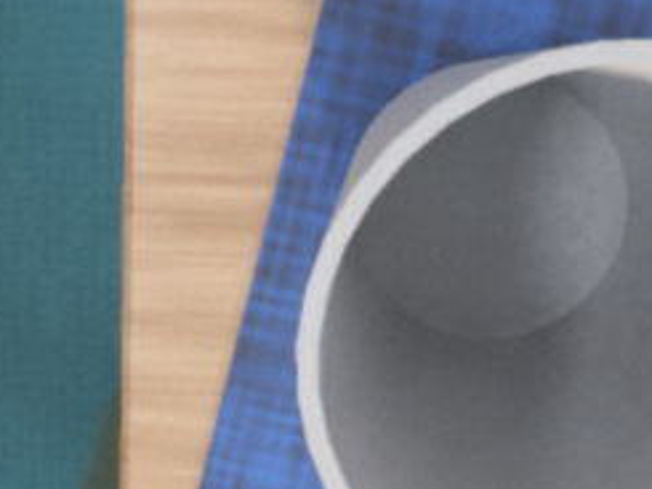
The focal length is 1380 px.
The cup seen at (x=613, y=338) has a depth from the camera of 285 mm.
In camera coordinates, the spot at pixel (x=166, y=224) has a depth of 302 mm.
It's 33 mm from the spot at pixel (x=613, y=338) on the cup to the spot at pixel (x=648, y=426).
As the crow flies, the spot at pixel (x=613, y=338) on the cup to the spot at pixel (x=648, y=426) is 33 mm.
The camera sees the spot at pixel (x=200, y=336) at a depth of 307 mm.
